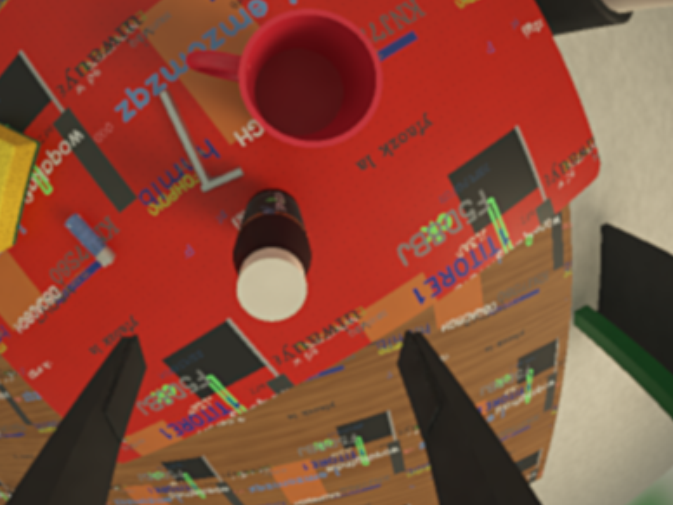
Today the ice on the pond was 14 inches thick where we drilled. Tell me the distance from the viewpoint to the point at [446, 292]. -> about 13.1 inches
